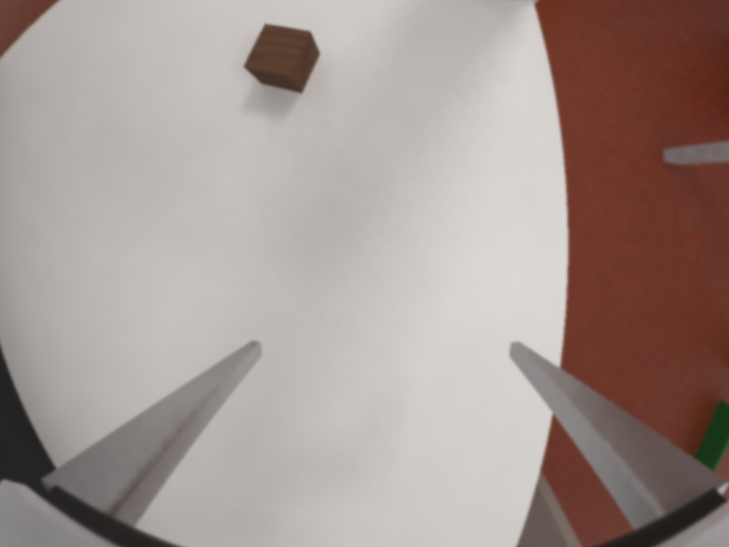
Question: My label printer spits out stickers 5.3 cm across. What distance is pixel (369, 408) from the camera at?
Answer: roughly 24.6 cm

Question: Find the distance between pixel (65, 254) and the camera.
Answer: roughly 24 cm

